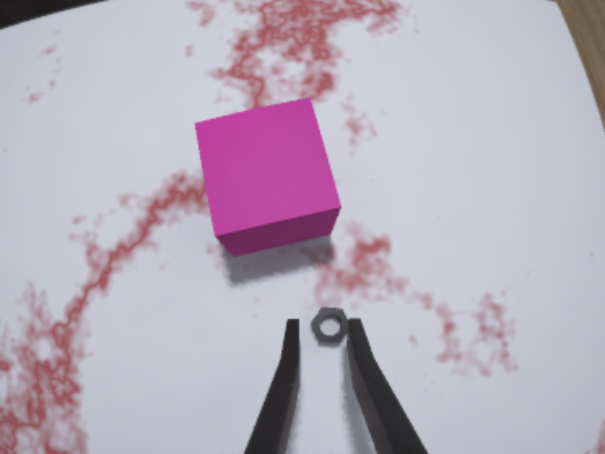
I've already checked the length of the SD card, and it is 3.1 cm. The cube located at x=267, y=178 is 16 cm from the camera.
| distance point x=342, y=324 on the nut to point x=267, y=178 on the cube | 7.6 cm |
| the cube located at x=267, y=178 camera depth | 16 cm |
